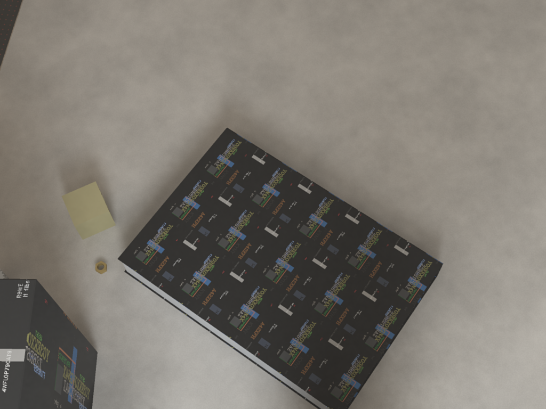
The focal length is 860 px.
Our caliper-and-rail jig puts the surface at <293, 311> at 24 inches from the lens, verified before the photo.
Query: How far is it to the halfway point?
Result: That would be 12 inches.
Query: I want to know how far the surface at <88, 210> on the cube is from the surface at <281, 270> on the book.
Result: 6 inches
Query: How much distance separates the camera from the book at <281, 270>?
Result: Depth: 24.5 inches.
